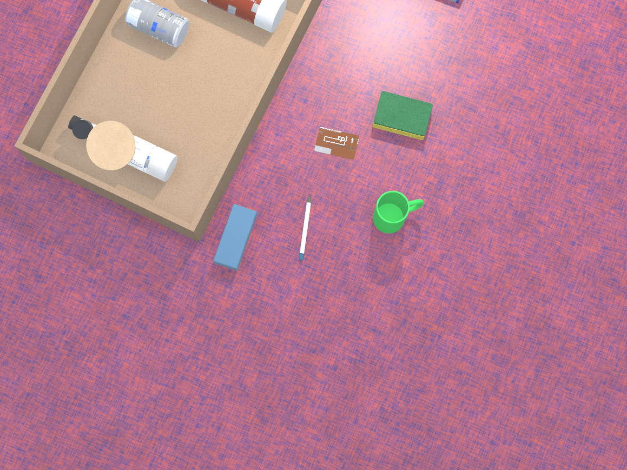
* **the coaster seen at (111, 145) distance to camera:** 2.26 meters.
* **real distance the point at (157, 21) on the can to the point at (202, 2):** 0.13 meters.
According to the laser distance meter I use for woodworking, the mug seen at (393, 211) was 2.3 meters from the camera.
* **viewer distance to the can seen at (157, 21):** 2.3 meters.
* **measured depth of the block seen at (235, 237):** 2.26 meters.
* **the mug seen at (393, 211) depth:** 2.3 meters.
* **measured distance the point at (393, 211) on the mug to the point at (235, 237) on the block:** 0.33 meters.
